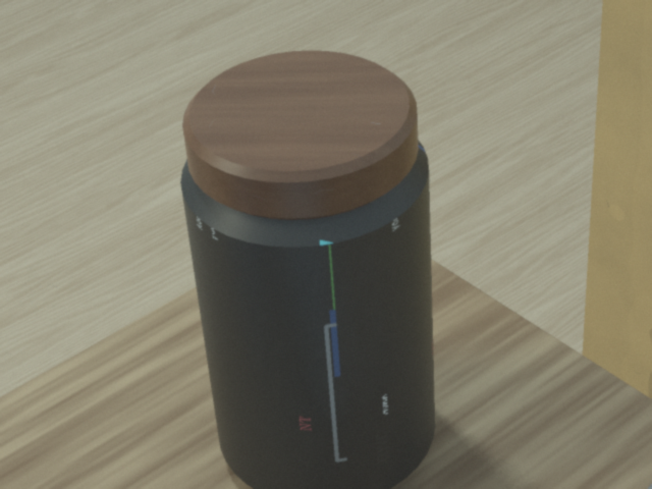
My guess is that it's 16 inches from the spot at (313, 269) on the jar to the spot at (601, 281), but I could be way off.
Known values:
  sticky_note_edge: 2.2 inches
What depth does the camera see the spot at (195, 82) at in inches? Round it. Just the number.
94
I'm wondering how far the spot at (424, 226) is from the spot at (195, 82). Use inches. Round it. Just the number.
79
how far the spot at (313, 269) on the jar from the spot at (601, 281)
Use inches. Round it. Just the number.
14
